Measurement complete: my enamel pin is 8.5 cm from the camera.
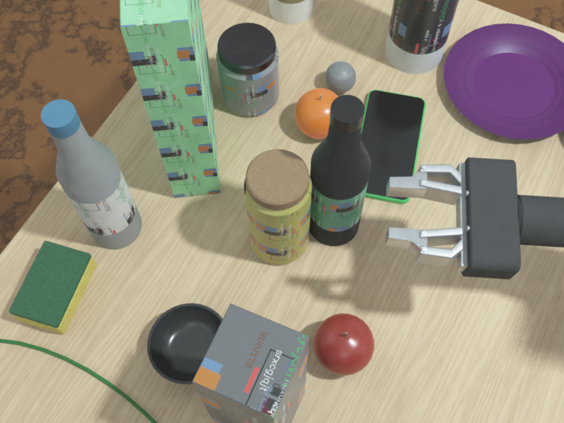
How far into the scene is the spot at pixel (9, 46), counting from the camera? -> Roughly 187 cm.
